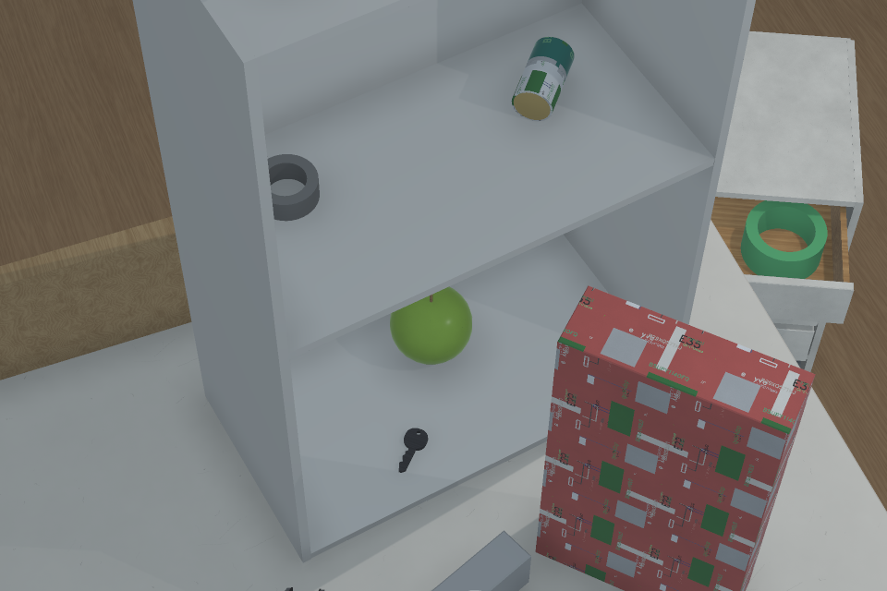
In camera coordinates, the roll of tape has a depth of 1.36 m.
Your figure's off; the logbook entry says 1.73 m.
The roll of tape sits 1.73 m from the camera.
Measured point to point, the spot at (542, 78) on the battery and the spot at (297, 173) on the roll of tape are 0.26 m apart.
